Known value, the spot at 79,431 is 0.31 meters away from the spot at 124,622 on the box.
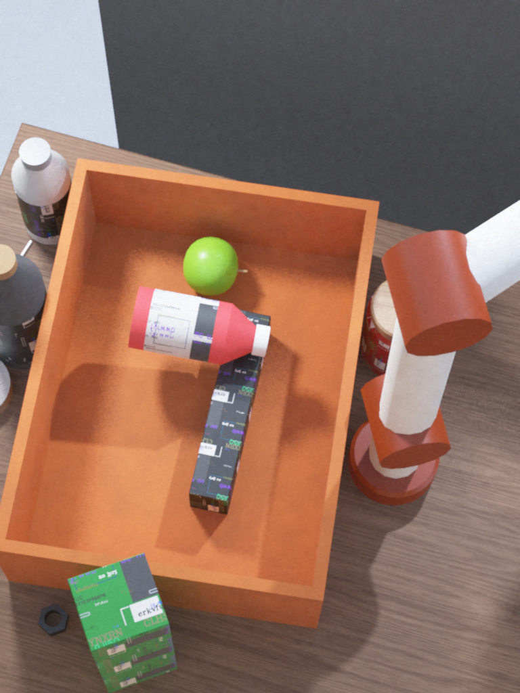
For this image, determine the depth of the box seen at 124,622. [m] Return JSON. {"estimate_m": 1.29}
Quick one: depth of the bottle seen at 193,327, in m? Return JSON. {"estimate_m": 1.49}
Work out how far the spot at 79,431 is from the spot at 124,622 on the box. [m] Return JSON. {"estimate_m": 0.31}
